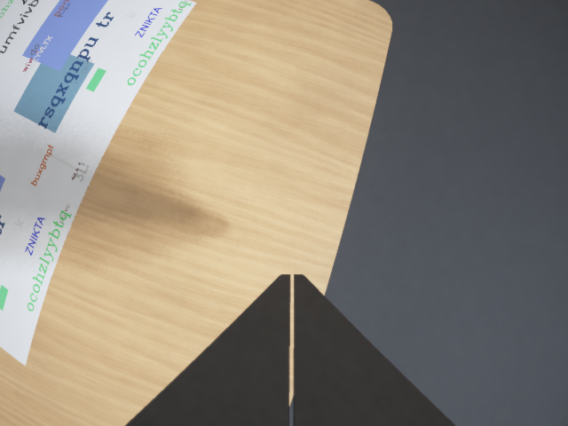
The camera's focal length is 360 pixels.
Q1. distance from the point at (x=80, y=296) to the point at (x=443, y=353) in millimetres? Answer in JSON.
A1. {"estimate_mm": 179}

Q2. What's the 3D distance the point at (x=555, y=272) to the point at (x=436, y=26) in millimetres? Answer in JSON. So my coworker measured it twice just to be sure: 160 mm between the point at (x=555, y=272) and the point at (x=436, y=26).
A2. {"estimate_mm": 160}

